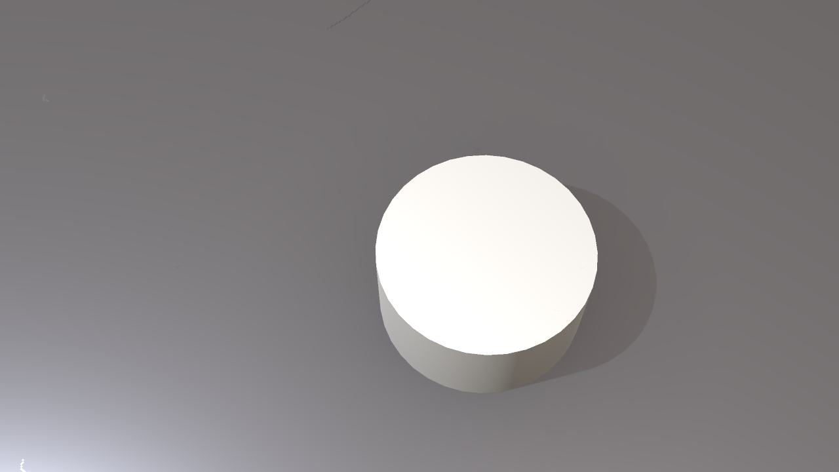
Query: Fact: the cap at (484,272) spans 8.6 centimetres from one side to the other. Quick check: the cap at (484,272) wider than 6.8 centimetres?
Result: Yes.
